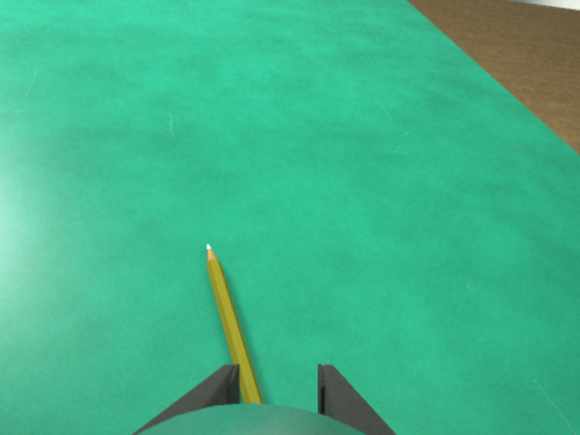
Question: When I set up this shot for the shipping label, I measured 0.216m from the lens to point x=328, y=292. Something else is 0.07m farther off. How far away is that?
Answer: 0.286m

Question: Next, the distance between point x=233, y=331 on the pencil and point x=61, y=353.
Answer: 0.068m

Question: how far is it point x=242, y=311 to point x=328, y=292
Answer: 0.045m

